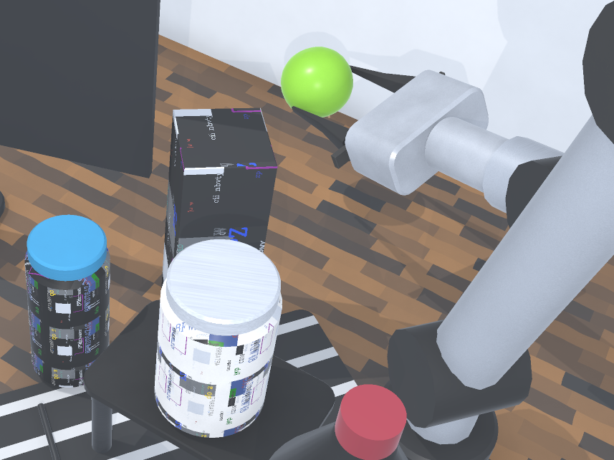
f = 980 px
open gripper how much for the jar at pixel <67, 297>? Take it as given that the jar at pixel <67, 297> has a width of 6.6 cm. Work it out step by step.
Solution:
Real size ~ 6.6 cm, as given
No estimate is needed, so the answer is 6.6 cm.
